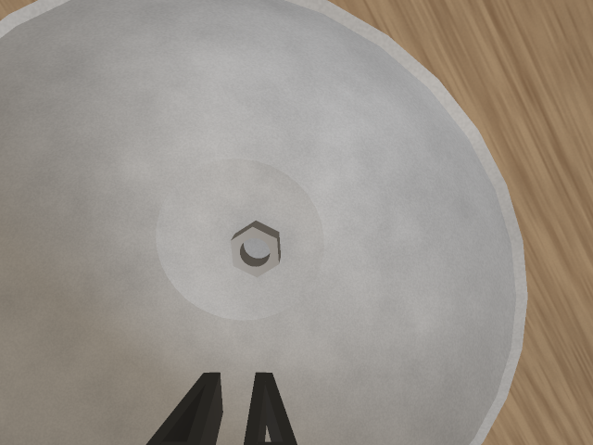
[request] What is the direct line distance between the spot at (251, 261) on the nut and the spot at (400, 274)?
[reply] Approximately 6.2 centimeters.
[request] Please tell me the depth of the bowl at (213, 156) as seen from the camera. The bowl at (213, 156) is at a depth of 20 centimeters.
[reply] I'll go with the given 20 centimeters.
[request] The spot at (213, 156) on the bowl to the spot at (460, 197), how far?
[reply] Straight line: 10.3 centimeters.
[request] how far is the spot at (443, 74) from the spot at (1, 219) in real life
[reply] I get 17.7 centimeters.
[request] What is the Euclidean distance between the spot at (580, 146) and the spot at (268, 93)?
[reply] 13.1 centimeters
